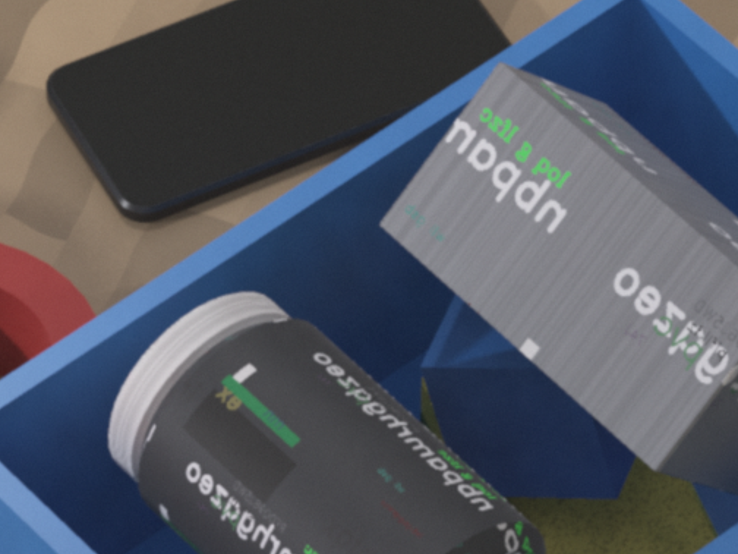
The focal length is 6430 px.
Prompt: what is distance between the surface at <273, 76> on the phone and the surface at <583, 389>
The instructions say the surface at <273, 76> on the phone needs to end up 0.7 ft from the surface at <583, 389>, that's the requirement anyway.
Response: around 0.9 ft

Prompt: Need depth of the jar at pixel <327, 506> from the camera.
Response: around 6.4 ft

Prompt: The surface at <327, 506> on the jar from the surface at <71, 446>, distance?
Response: around 0.4 ft

